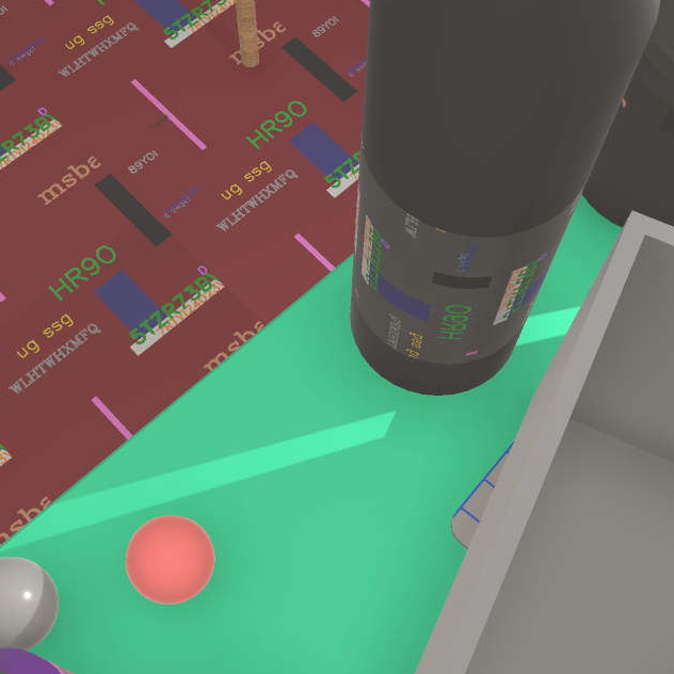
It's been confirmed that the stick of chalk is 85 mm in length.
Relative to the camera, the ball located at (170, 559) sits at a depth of 438 mm.
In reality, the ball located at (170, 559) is 38 mm wide.
